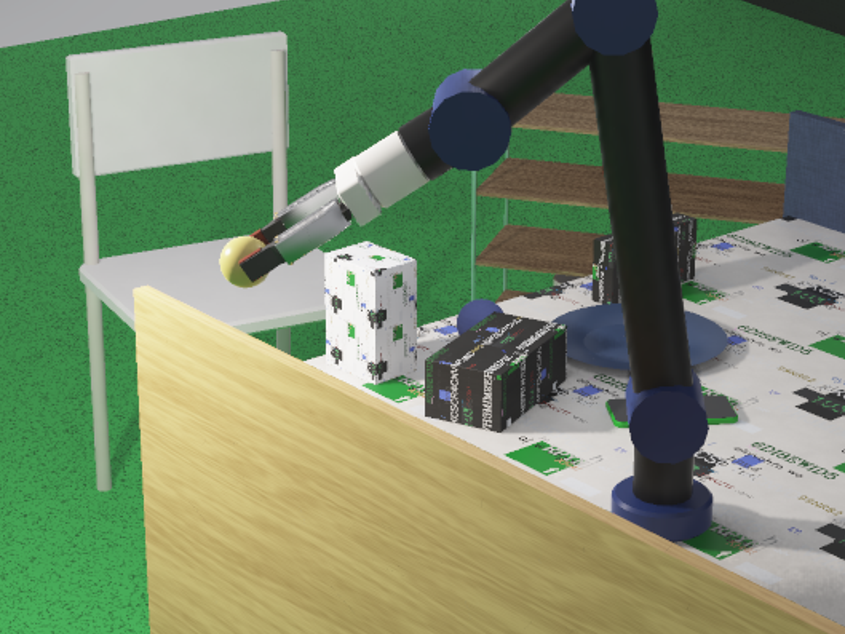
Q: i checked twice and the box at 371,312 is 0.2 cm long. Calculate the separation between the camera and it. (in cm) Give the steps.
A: 0.2 cm can't be right, so I'll go by the picture.
True span ≈ 17.9 cm
Opposite edges: (370, 243), (370, 382)
Span in the image = 382 - 243 = 139 px
Focal length ≈ 2150 px
Distance = focal length * true span / span in the image = 2150 * 17.9 / 139 = 276.9 cm
